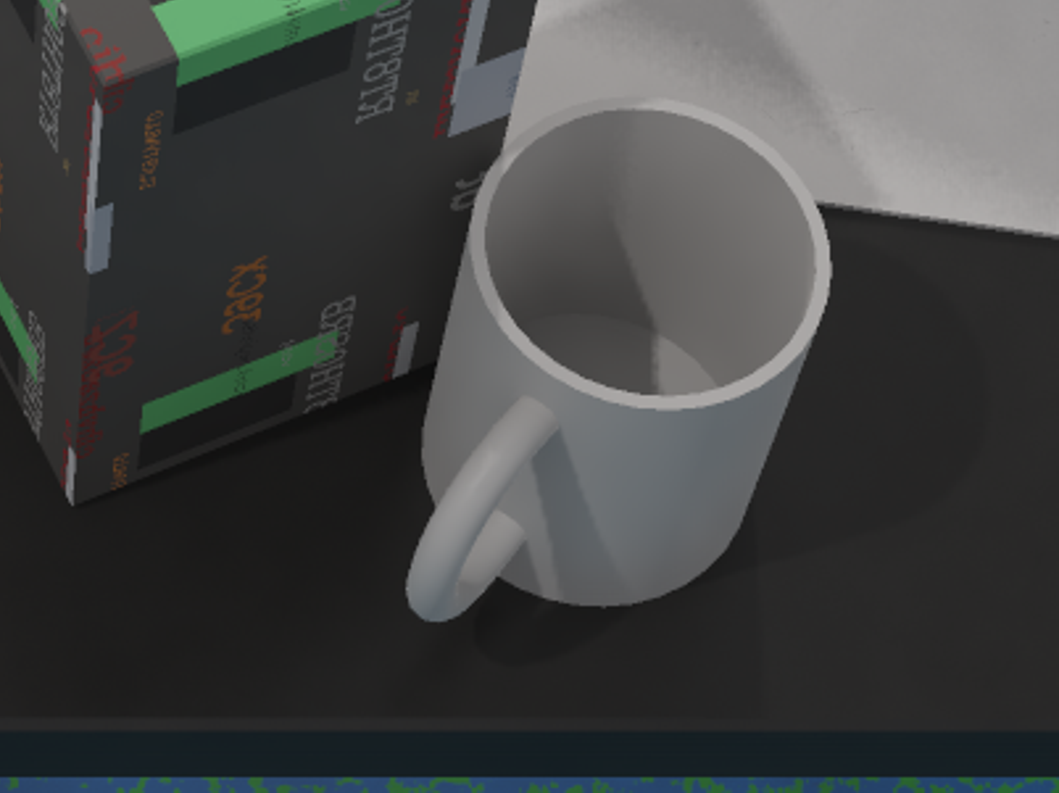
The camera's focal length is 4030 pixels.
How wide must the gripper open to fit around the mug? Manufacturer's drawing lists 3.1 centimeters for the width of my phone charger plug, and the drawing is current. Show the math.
Depth ~ 81.6 cm
Endpoints: (446, 336), (780, 413)
Apparent span = sqrt((780 - 446)**2 + (413 - 336)**2) = 343 px
Physical span = depth * apparent span / focal length = 81.6 * 343 / 4030 = 6.9 cm
